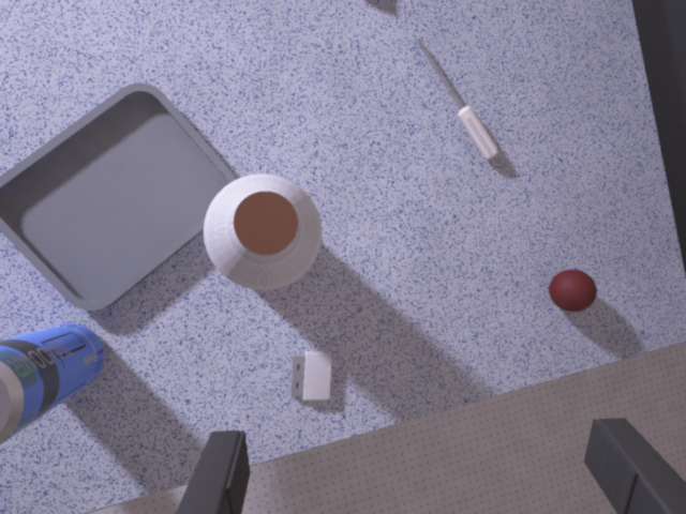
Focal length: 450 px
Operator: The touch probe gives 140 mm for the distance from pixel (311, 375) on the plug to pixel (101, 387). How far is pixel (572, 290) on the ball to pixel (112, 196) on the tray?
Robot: 334 mm.
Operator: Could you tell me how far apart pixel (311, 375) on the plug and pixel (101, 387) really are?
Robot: 140 mm.
